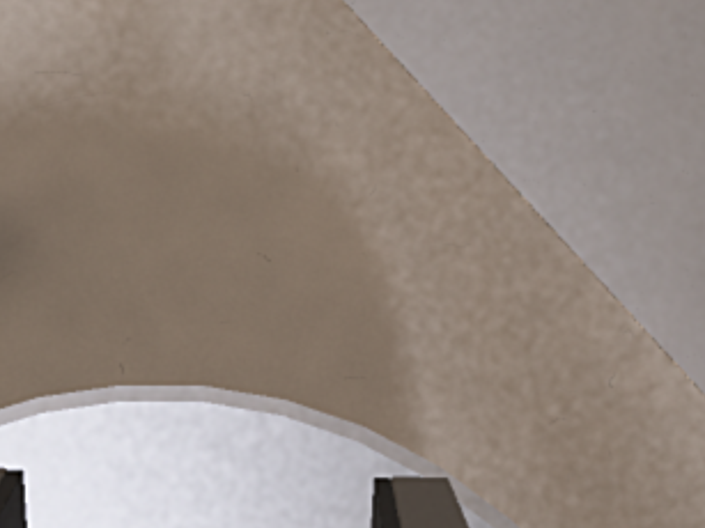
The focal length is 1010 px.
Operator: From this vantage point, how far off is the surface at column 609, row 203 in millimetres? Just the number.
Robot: 1406
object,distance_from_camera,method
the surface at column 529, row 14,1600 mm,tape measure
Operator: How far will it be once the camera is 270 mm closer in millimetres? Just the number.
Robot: 1330
